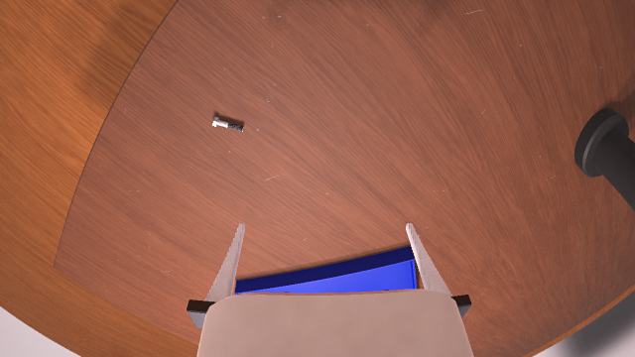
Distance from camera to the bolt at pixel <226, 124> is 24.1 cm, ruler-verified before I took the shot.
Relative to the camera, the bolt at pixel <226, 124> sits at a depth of 24.1 cm.
